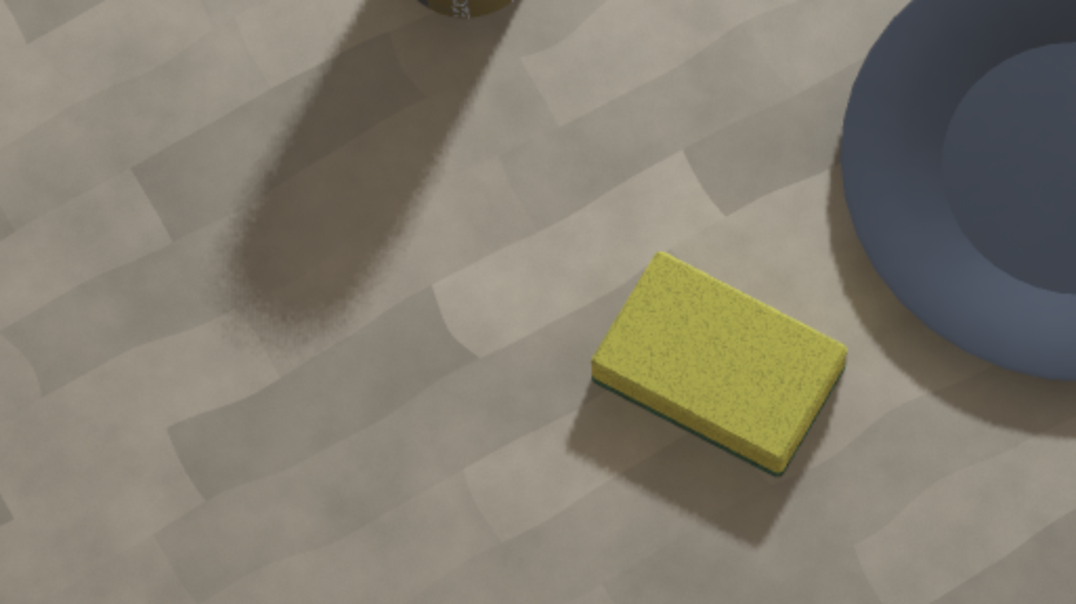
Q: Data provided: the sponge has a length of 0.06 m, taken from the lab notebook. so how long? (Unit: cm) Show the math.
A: Actual size ≈ 6.0 cm (given)
There's nothing to calculate: the length is 6.0 cm.
